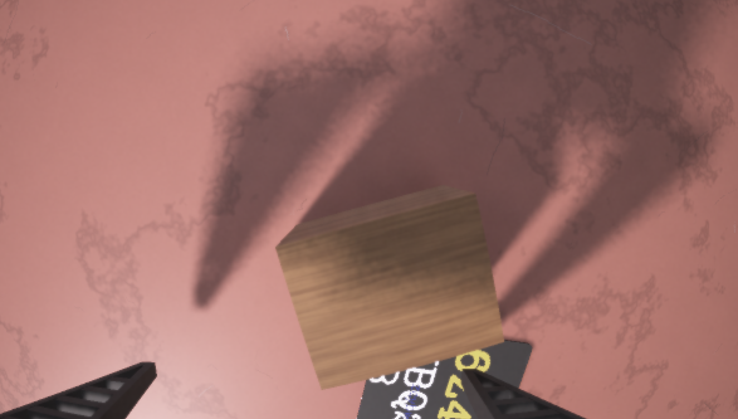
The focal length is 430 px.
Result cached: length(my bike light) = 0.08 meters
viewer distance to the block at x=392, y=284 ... 0.09 meters.
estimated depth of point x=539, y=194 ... 0.13 meters.
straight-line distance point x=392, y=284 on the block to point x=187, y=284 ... 0.07 meters.
